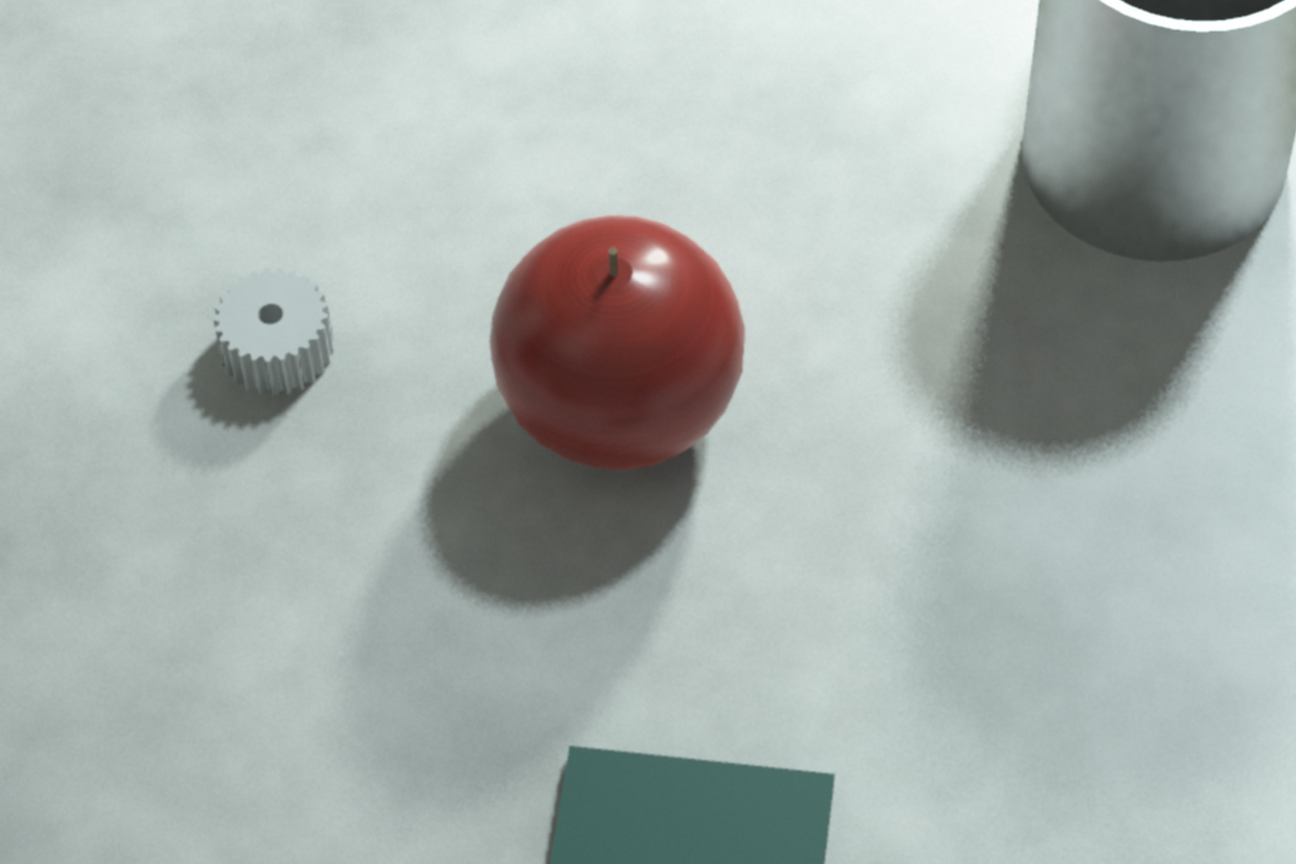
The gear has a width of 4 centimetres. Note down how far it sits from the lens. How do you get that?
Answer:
True span = 4.0 cm (from the question)
Endpoints: (218, 342), (330, 321)
Span in the image = √((330 − 218)² + (342 − 321)²) = 114 px
Focal length ≈ 3360 px
Distance from the camera = focal length × true span / span in the image = 3360 × 4.0 / 114 = 117.9 cm
